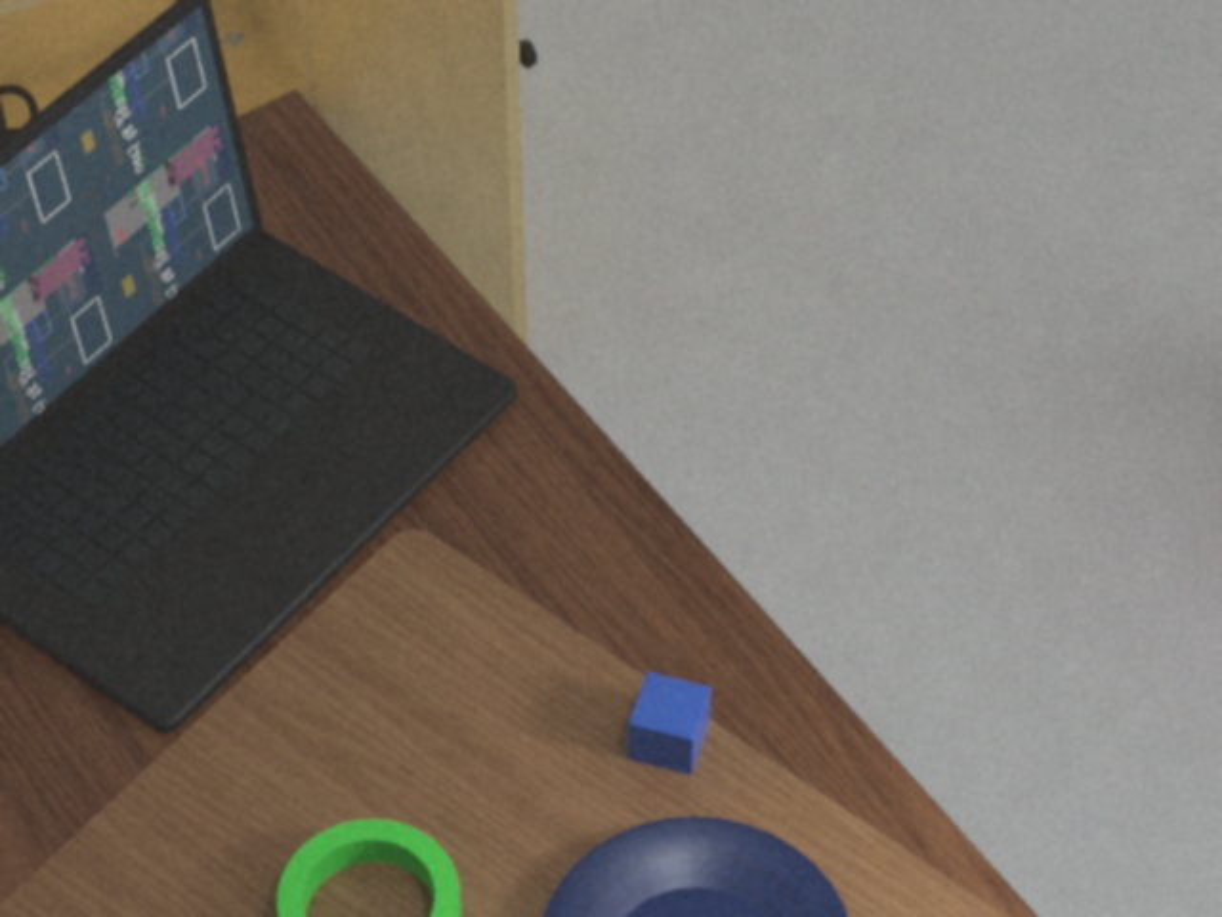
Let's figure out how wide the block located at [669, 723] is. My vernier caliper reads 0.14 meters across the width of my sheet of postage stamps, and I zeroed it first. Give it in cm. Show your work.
Distance from the camera ≈ 189.8 cm
Endpoints: (633, 714), (705, 732)
Span in the image = √((705 - 633)² + (732 - 714)²) = 74 px
Focal length ≈ 3230 px
Physical span = distance from the camera × span in the image / focal length = 189.8 × 74 / 3230 = 4.3 cm
